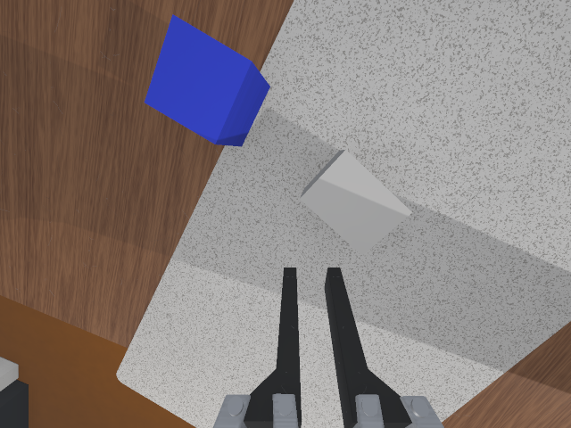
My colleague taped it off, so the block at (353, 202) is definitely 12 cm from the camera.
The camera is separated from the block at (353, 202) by 12 cm.
